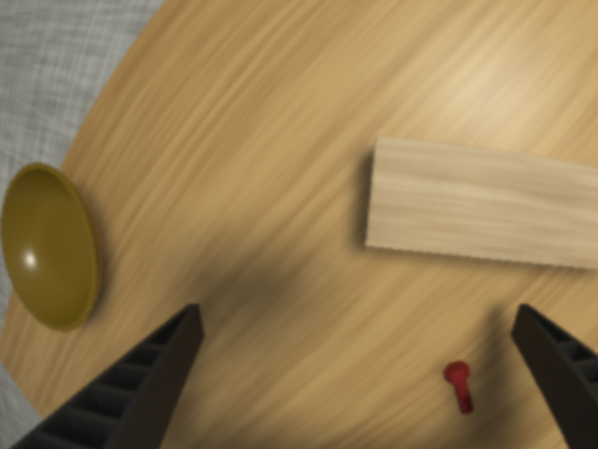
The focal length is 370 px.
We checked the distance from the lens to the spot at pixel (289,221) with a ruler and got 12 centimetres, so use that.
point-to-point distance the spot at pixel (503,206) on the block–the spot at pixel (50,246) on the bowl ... 18.1 centimetres
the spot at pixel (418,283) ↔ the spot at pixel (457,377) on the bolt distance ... 3.4 centimetres
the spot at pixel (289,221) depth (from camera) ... 12 centimetres
